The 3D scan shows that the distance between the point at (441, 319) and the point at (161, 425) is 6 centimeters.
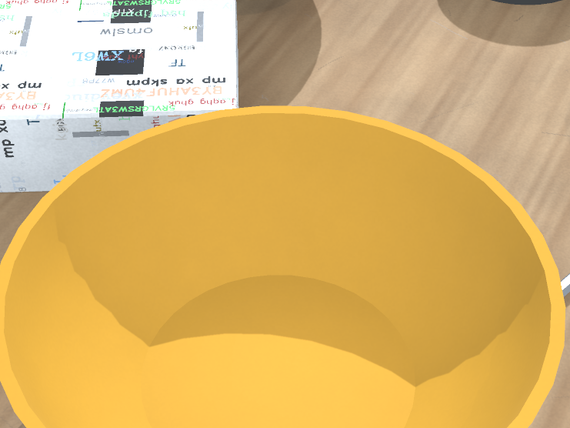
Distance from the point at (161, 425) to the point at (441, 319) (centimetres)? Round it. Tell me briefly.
6 centimeters, as you mentioned.
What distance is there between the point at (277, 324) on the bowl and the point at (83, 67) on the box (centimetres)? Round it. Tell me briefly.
It comes to 8 centimeters.
